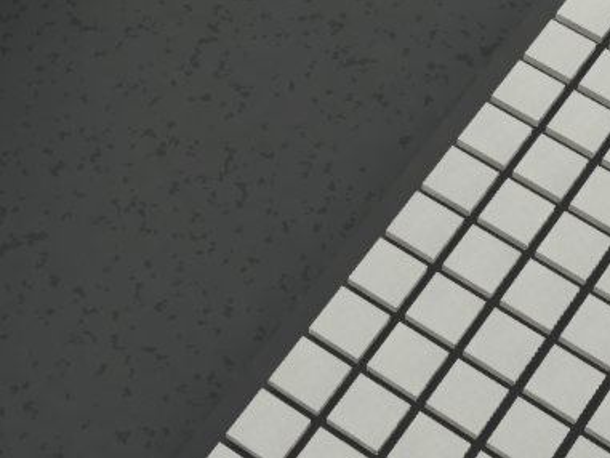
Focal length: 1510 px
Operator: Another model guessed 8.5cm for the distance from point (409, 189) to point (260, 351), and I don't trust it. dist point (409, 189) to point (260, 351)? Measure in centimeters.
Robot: 6.7cm
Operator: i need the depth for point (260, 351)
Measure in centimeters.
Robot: 41.1cm
